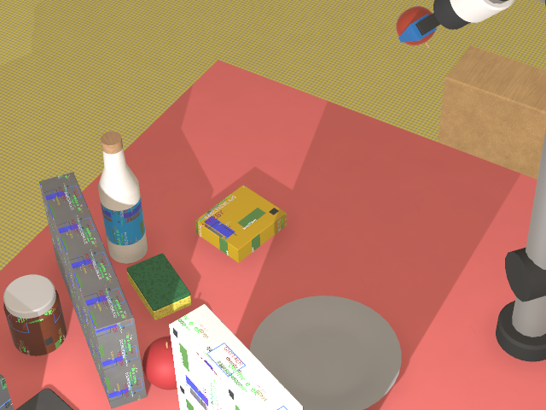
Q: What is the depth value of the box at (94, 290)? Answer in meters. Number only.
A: 1.52
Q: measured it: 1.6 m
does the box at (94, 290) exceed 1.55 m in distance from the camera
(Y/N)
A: Y.
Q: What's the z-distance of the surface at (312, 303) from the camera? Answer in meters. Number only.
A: 1.79
